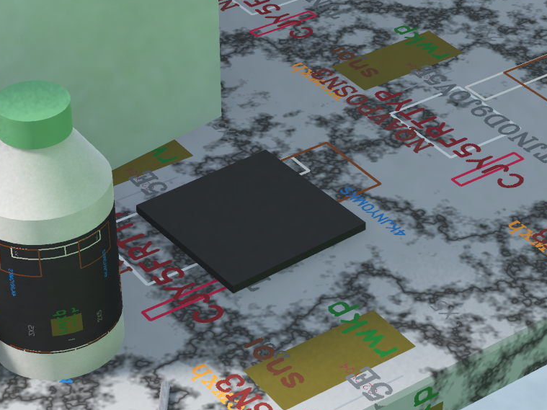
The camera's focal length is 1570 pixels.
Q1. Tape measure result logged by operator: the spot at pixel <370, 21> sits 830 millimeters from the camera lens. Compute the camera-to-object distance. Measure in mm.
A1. 830 millimeters

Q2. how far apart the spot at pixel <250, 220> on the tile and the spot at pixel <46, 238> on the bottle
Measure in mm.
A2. 136 millimeters

